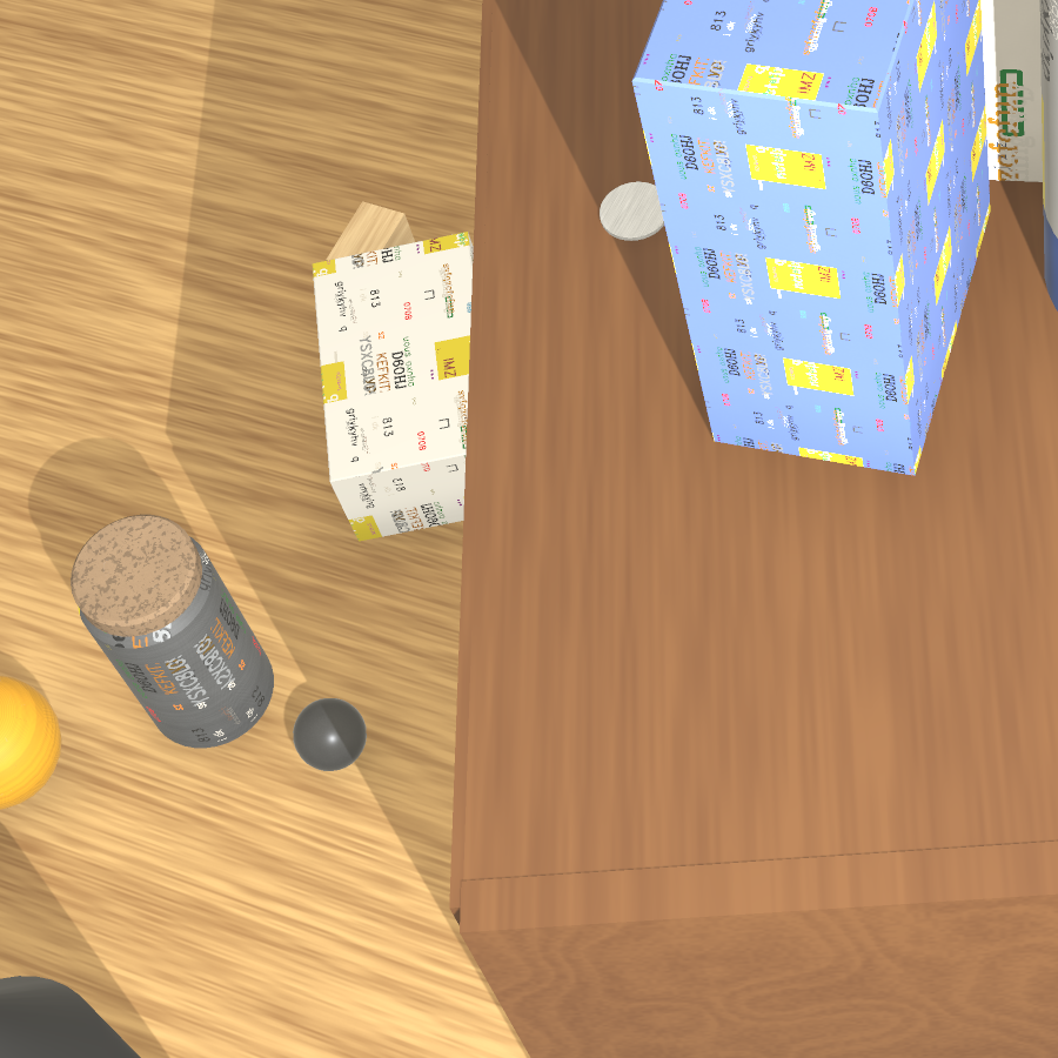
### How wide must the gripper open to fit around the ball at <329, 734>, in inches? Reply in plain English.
The ball at <329, 734> measures 1.5 in across.

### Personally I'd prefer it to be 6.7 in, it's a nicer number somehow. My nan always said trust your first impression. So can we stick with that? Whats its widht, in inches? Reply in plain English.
The ball at <329, 734> has a width of 1.5 in.

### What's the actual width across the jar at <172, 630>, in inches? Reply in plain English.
The true width of the jar at <172, 630> is 2.7 in.

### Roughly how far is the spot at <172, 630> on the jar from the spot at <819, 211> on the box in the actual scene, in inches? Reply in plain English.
The Euclidean distance from the spot at <172, 630> on the jar to the spot at <819, 211> on the box measures 25.8 in.

